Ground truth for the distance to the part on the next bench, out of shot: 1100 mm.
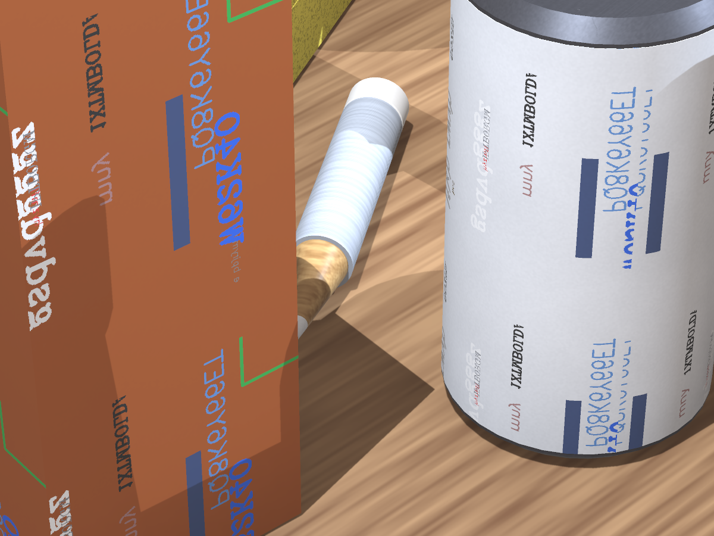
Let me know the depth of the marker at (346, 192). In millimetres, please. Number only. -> 649
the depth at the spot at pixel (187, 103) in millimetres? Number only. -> 488
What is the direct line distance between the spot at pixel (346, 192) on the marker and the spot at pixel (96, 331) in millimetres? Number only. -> 159
